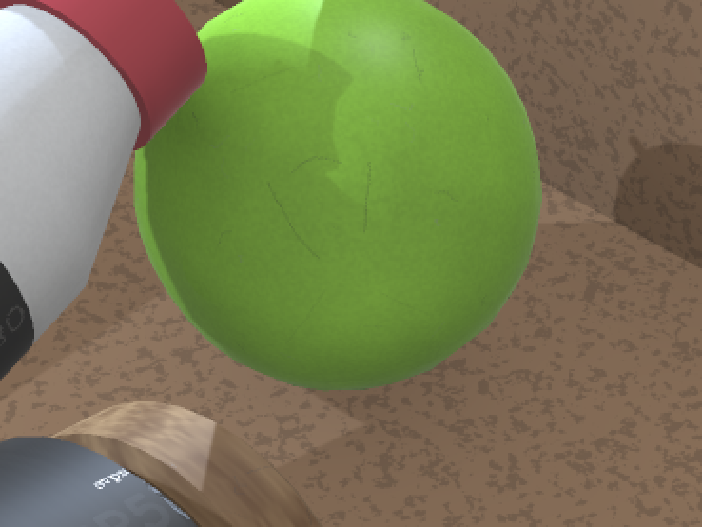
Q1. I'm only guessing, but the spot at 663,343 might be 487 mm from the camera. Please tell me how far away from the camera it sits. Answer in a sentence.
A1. That's 457 mm.

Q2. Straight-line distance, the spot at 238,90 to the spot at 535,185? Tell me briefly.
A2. Close to 49 mm.

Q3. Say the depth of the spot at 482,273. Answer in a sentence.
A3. Its depth is about 417 mm.

